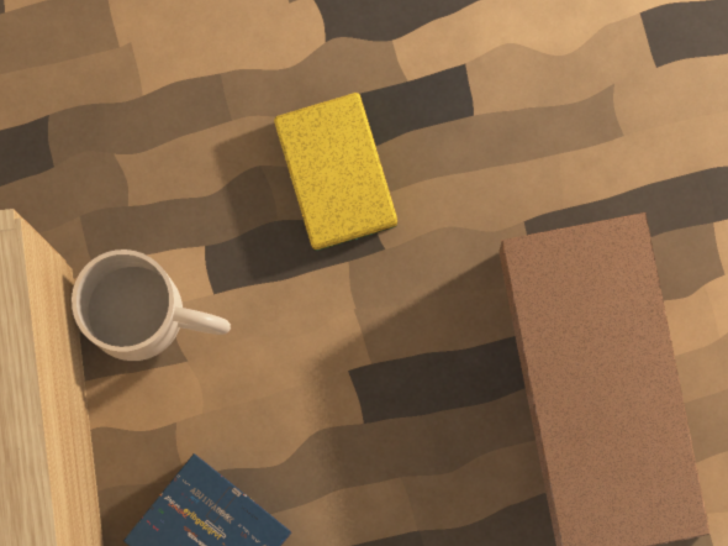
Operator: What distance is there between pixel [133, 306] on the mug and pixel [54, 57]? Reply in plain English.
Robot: The segment joining pixel [133, 306] on the mug and pixel [54, 57] has a length of 0.6 ft.
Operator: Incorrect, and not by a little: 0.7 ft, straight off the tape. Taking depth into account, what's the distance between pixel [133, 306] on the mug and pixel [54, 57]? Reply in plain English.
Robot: The straight-line distance between pixel [133, 306] on the mug and pixel [54, 57] is 0.7 ft.
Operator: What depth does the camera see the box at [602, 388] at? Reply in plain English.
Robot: Relative to the camera, the box at [602, 388] sits at a depth of 8.4 ft.
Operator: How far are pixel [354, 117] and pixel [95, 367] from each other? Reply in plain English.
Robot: The straight-line distance between pixel [354, 117] and pixel [95, 367] is 0.9 ft.
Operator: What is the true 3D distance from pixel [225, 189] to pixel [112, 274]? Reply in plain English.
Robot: The segment joining pixel [225, 189] and pixel [112, 274] has a length of 0.4 ft.
